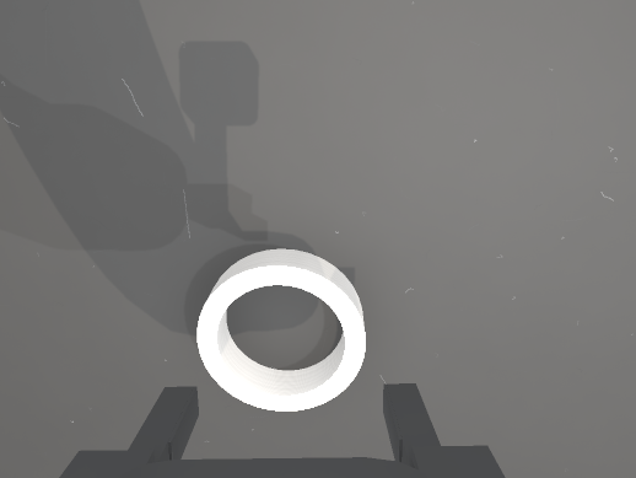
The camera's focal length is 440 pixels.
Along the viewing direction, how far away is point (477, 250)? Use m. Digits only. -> 0.265
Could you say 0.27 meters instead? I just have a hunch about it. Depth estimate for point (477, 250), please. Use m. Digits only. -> 0.265
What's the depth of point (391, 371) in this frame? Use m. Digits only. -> 0.299
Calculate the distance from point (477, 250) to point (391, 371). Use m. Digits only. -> 0.099
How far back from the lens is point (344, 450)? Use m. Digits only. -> 0.324
